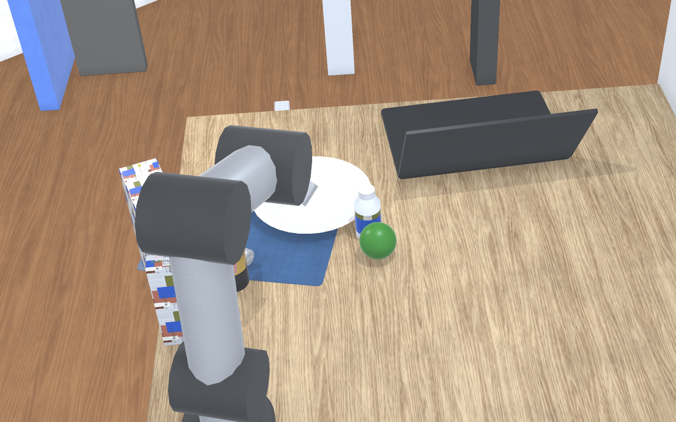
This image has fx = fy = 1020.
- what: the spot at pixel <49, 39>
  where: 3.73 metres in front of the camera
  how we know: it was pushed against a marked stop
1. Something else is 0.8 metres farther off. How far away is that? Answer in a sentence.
It works out to 4.53 metres.
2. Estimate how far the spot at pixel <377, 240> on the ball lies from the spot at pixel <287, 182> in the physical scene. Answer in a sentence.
Taking depth into account, the spot at pixel <377, 240> on the ball and the spot at pixel <287, 182> are 0.39 metres apart.
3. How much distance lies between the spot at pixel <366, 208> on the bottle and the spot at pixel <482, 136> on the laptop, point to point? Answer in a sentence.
A string stretched from the spot at pixel <366, 208> on the bottle to the spot at pixel <482, 136> on the laptop would measure 0.25 metres.
